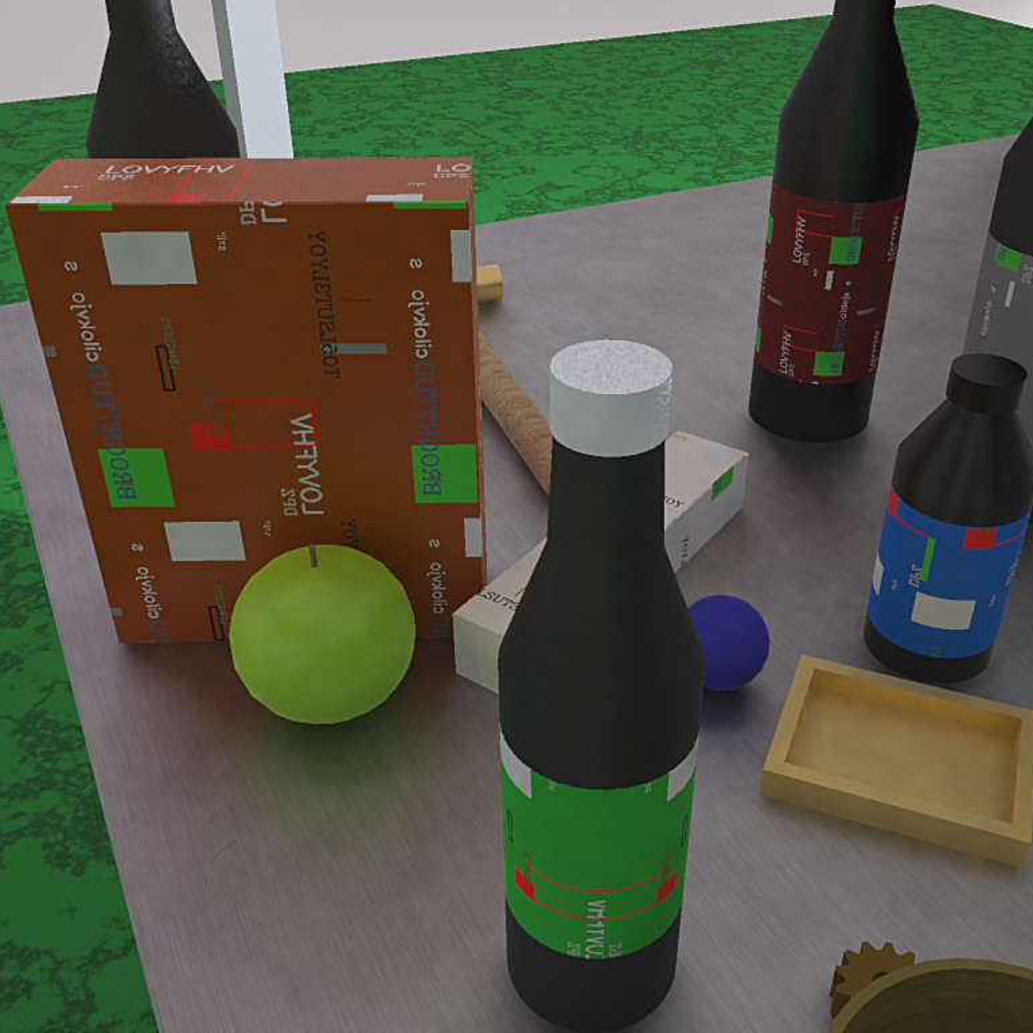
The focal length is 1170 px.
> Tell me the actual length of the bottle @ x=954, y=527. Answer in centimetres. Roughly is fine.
~15 centimeters
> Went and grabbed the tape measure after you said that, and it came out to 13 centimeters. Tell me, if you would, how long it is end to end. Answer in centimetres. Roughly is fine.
13 centimeters
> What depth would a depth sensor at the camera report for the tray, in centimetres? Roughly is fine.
~43 centimeters
